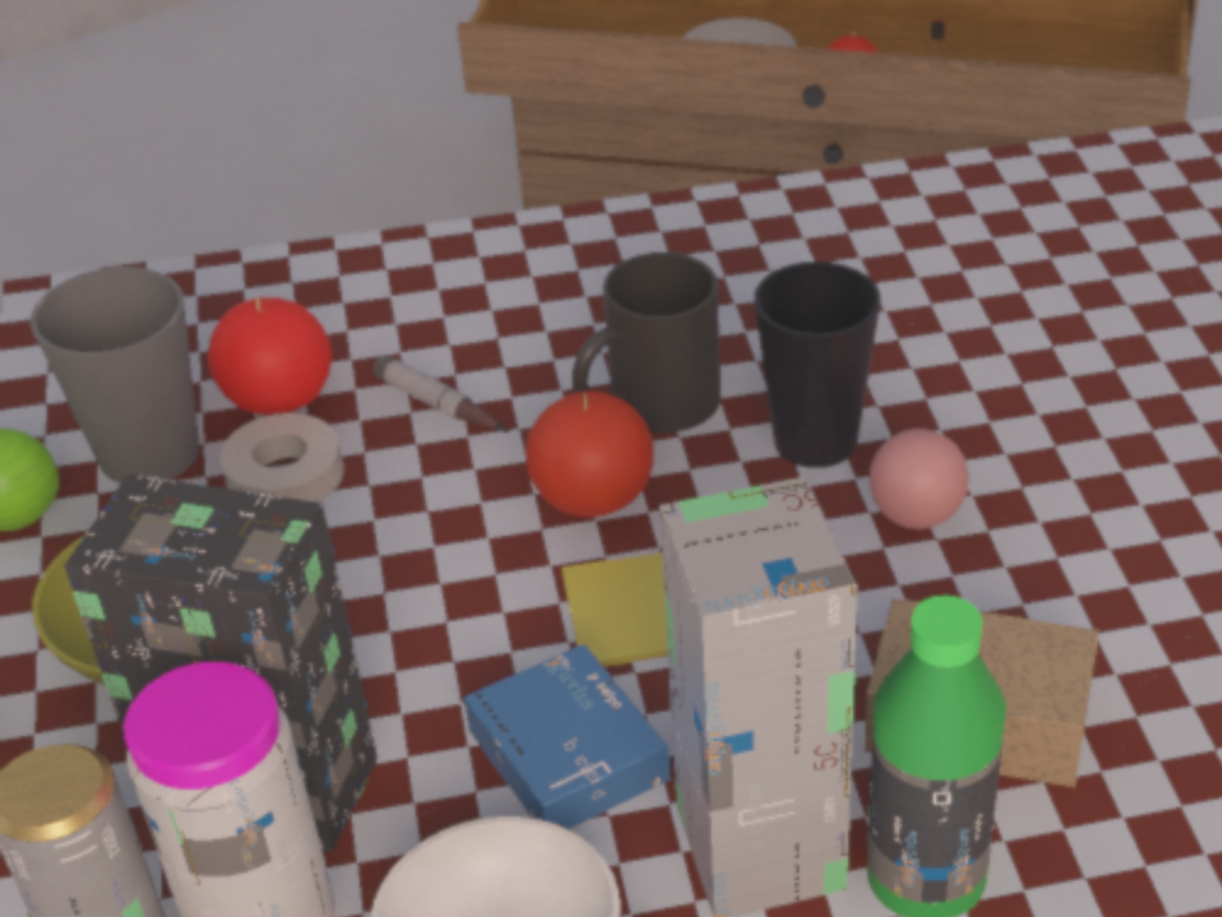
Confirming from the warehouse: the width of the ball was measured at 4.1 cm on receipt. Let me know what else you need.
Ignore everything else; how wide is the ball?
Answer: 4.1 cm
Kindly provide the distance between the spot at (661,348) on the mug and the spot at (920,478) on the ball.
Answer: 12.9 cm
